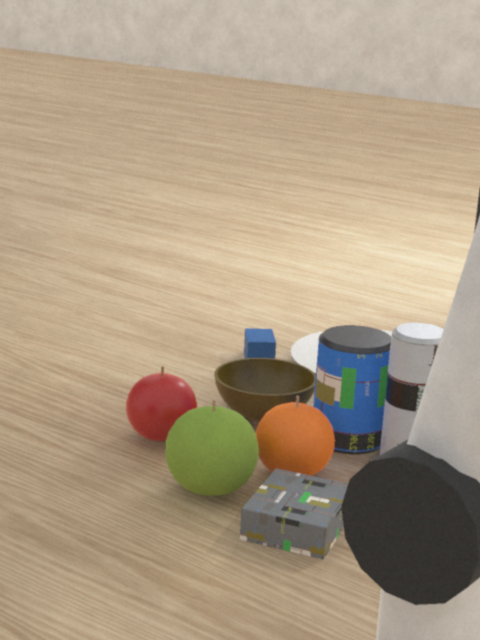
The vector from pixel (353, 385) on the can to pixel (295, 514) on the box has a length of 7.6 inches.
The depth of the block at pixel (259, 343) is 51.5 inches.
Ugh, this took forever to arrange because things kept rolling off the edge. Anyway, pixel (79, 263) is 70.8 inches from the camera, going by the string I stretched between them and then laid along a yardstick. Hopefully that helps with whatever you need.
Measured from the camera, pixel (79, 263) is 70.8 inches away.
